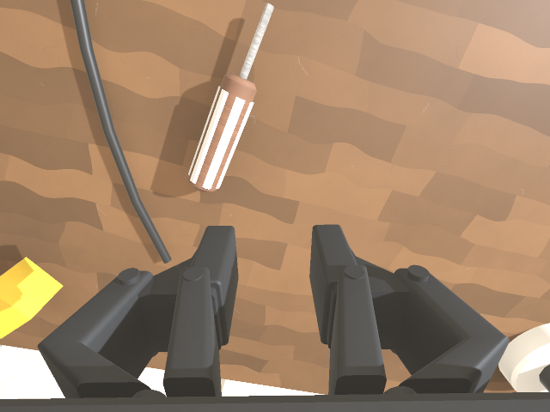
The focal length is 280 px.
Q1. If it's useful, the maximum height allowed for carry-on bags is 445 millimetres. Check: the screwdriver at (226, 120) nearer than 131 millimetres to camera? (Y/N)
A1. N

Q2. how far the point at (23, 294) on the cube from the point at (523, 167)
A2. 380 millimetres

